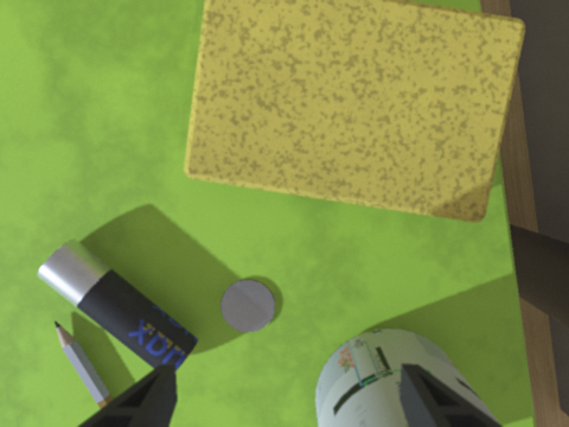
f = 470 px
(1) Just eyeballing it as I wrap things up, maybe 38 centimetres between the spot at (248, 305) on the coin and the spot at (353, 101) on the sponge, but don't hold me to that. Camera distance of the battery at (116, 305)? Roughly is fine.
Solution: That's 19 centimetres.
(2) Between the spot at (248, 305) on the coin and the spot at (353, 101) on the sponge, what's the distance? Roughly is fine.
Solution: Around 10 centimetres.
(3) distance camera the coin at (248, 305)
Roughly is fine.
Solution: It's 21 centimetres away.
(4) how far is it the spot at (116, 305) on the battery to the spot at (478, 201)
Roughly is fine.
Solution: They're about 15 centimetres apart.
